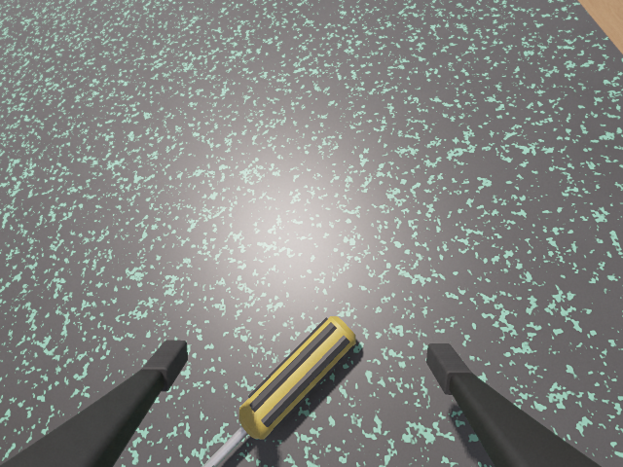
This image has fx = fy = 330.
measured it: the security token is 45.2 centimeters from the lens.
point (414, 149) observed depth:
24.5 centimeters.
